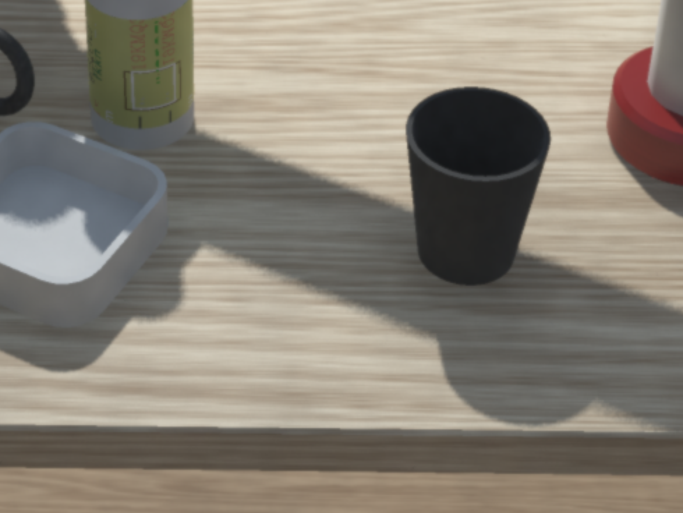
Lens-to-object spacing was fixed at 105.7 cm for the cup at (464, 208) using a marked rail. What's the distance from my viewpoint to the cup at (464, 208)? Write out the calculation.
Depth: about 105.7 cm (as stated)
Answer: 105.7 cm
